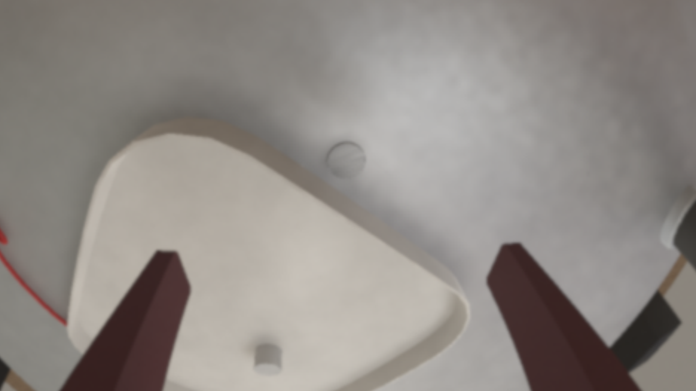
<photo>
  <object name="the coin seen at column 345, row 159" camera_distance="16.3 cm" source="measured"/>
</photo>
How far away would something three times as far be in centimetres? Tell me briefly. It works out to 48.9 cm.
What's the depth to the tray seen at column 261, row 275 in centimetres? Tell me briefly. The depth of the tray seen at column 261, row 275 is 19.6 cm.
